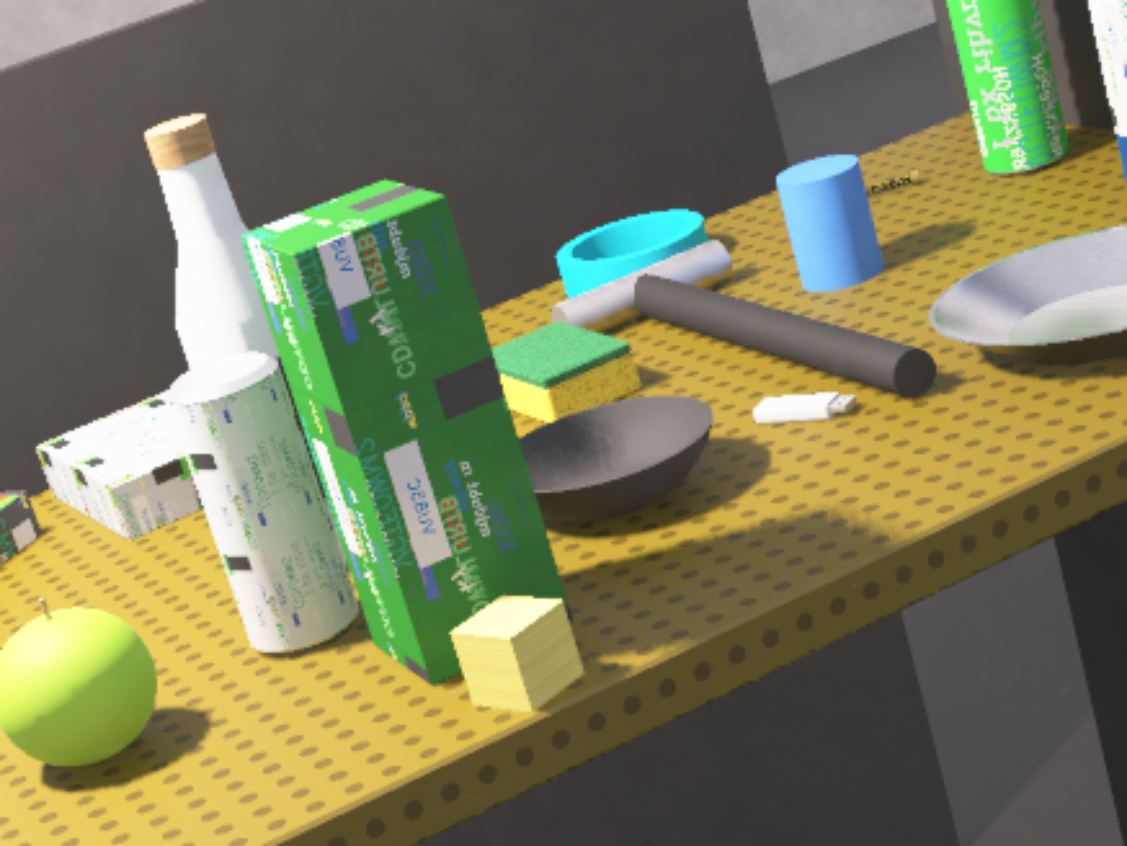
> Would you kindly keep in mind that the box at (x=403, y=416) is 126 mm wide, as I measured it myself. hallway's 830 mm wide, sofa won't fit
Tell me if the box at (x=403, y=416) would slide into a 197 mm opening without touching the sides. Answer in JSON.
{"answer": true}
